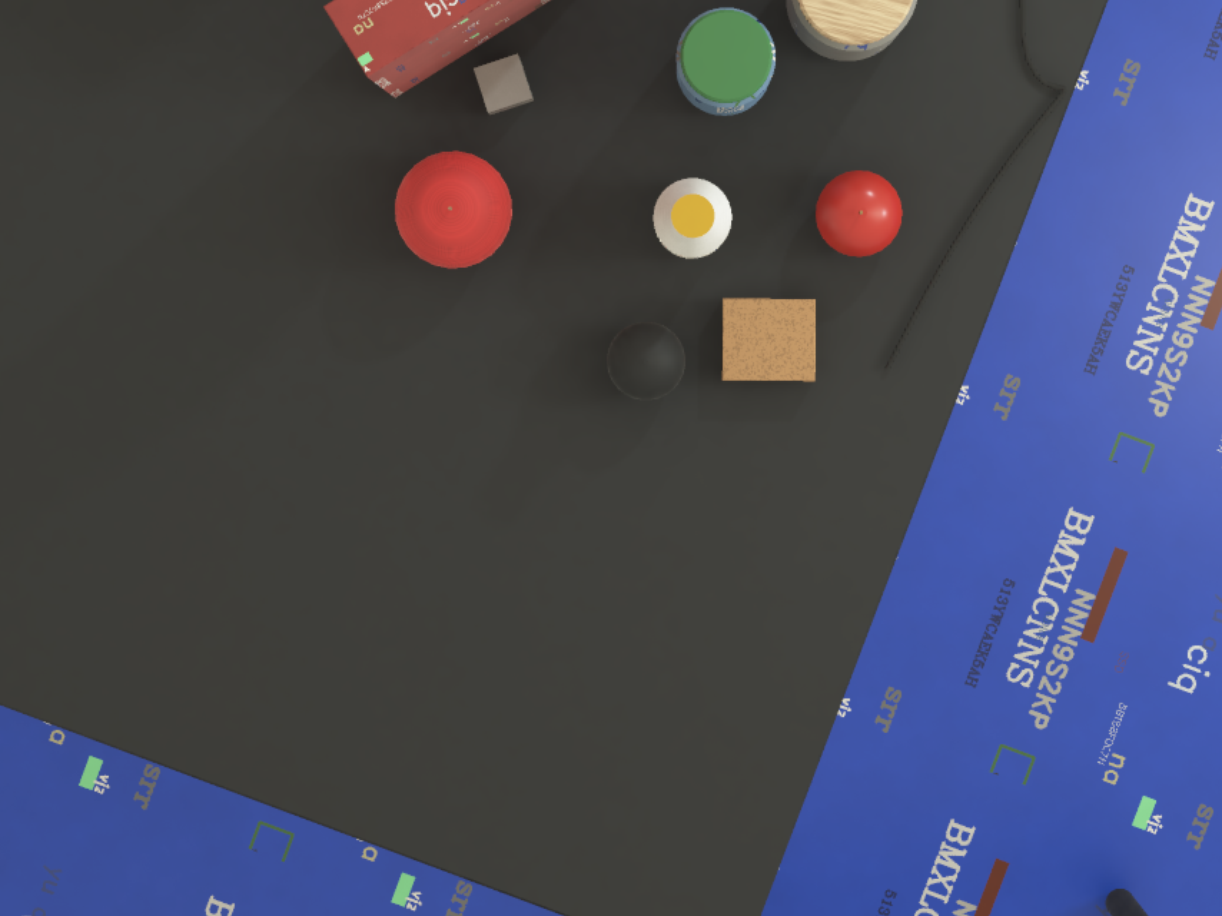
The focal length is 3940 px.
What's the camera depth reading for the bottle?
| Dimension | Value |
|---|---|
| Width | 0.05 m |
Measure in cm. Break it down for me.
Physical size = 5.0 cm (given)
Opposite edges: (654, 218), (730, 218)
Size in the image = 730 - 654 = 76 px
Distance from the camera = focal length * physical size / size in the image = 3940 * 5.0 / 76 = 259.2 cm
